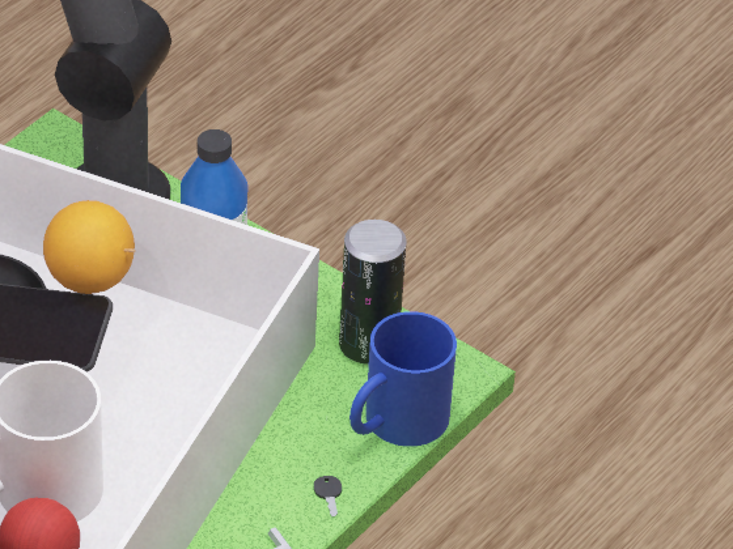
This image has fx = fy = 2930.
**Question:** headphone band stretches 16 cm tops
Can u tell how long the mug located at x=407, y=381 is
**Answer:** Roughly 12 cm.

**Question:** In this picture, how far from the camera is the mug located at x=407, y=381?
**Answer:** Roughly 246 cm.

